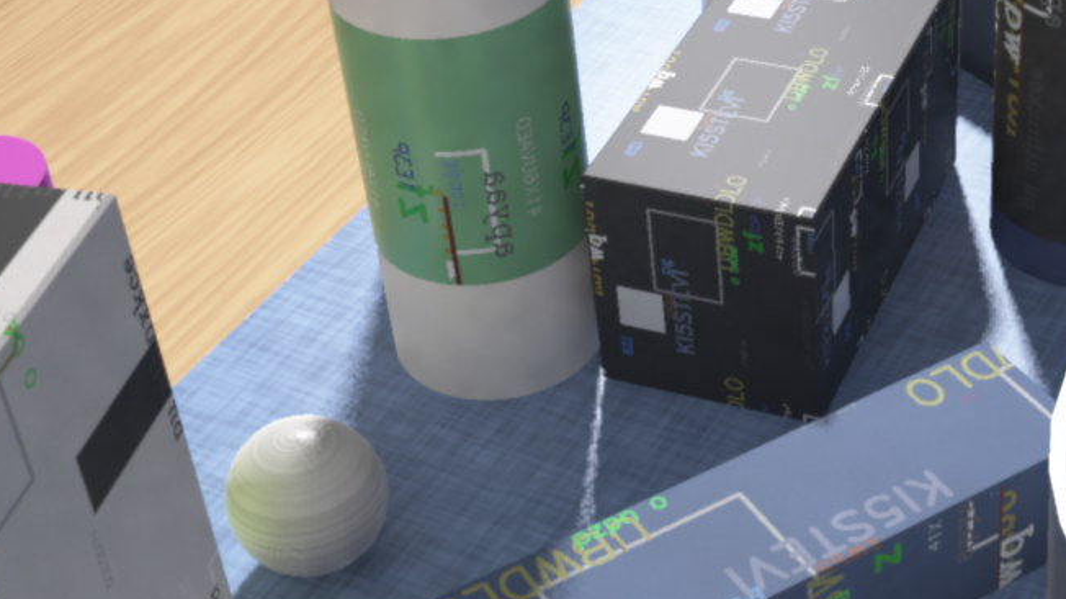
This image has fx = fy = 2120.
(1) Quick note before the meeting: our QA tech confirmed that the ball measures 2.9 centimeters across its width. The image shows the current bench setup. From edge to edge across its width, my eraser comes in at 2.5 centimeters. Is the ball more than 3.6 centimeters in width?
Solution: nope
